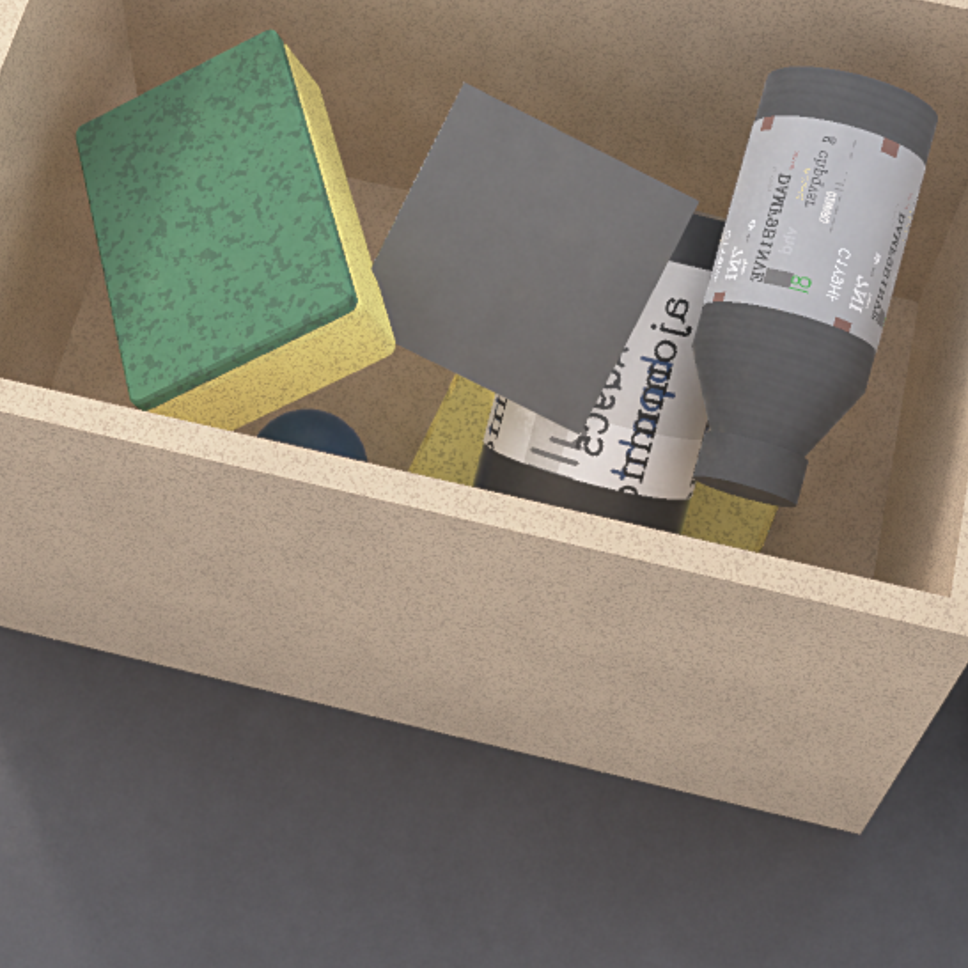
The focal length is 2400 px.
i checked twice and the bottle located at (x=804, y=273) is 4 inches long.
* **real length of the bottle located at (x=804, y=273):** 4 inches
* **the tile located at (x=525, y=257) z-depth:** 23 inches
